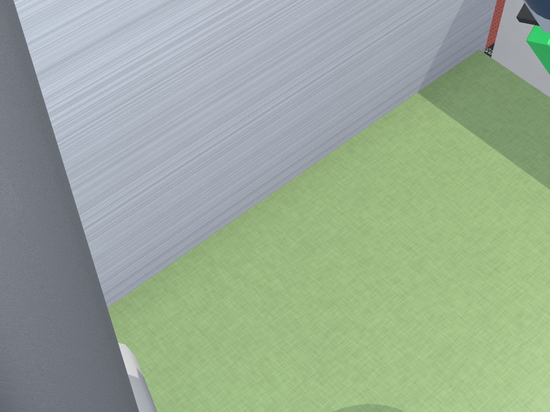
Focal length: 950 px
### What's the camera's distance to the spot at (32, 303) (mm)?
402 millimeters.

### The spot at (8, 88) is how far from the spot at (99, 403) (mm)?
224 millimeters.

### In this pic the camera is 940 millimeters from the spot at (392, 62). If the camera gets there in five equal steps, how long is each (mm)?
188 millimeters.

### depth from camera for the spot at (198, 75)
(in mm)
736 millimeters.

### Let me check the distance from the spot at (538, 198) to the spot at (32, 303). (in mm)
644 millimeters.

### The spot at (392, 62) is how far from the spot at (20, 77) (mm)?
652 millimeters.

